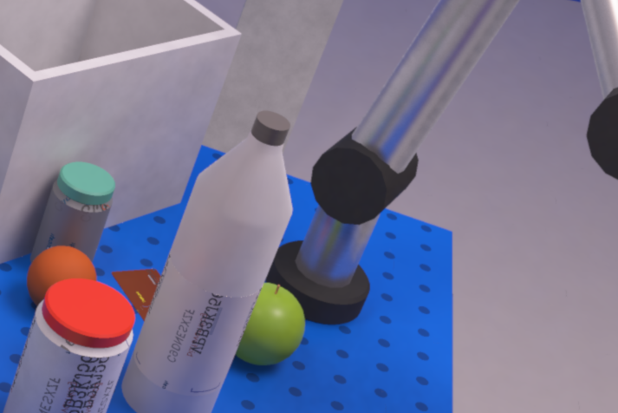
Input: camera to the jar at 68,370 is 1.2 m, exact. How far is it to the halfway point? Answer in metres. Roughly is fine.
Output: 0.6 m
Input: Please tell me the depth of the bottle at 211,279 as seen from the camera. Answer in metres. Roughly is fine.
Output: 1.3 m
